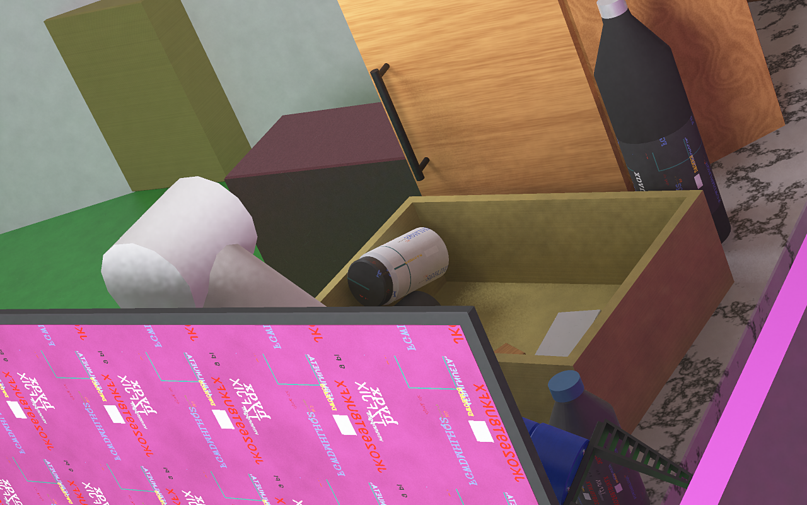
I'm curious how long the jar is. About 0.12 meters
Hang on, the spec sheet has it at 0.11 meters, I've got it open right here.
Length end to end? 0.11 meters
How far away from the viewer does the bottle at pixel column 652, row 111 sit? About 1.63 meters
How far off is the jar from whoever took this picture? About 1.69 meters
